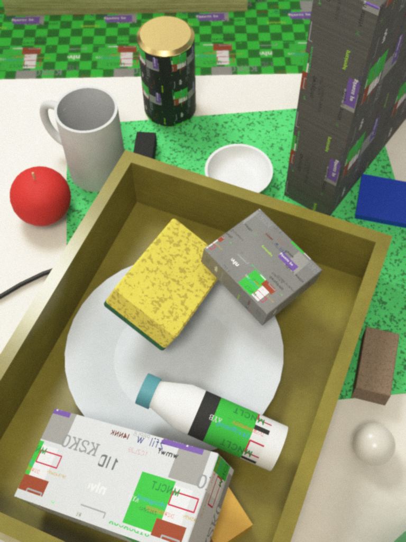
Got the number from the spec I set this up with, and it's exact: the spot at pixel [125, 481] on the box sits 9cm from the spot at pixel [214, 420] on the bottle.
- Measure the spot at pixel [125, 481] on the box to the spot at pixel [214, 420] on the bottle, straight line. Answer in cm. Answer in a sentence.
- You said it's 9cm.
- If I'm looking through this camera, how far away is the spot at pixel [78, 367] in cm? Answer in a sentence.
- The camera is 67cm from the spot at pixel [78, 367].
